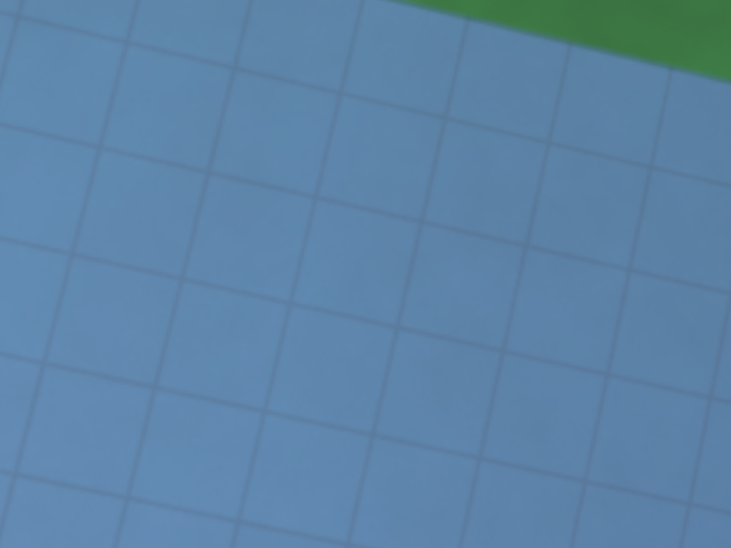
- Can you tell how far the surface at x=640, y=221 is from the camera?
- roughly 13.9 in
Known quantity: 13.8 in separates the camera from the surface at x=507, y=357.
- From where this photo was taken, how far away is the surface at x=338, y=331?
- roughly 13.8 in
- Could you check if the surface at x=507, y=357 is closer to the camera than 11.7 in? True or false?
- false
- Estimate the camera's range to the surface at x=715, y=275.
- roughly 13.9 in
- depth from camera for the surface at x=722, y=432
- roughly 13.8 in
